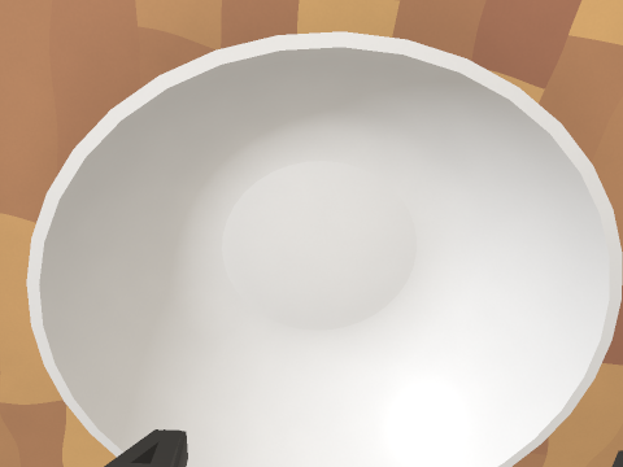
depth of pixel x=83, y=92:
17 cm.
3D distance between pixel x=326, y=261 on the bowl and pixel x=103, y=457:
13 cm.
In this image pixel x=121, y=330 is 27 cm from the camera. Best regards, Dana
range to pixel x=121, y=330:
27 cm.
